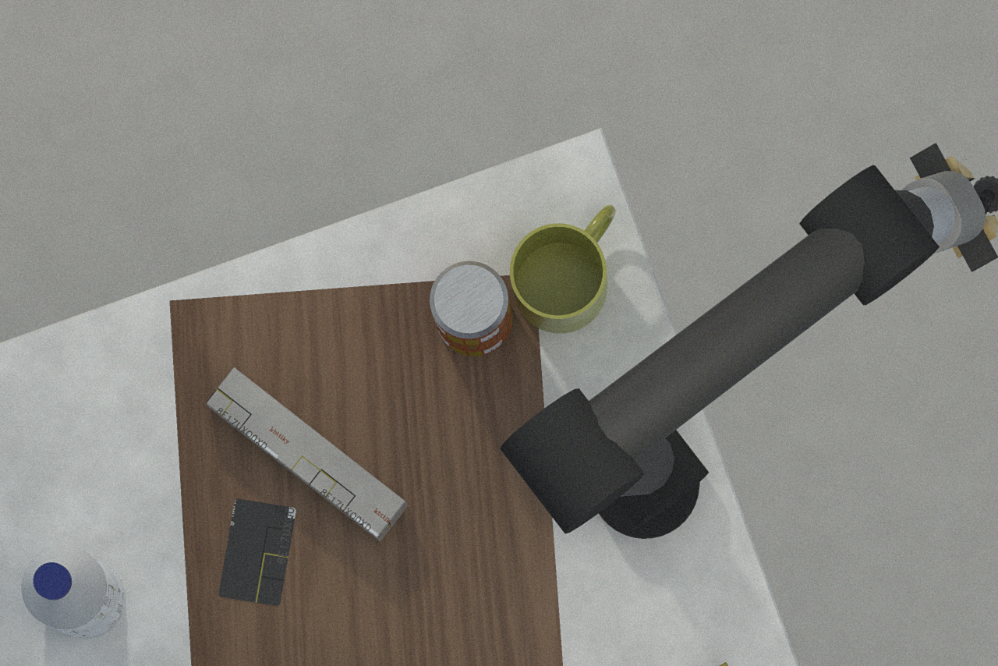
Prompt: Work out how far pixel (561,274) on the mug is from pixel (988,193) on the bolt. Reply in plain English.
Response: That's roughly 1.4 ft.

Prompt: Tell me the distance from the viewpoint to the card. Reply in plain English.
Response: Approximately 11.5 ft.

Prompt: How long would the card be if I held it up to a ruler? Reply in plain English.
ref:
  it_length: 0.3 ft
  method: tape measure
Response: It's 0.3 ft long.

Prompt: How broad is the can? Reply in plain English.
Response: 0.2 ft wide.

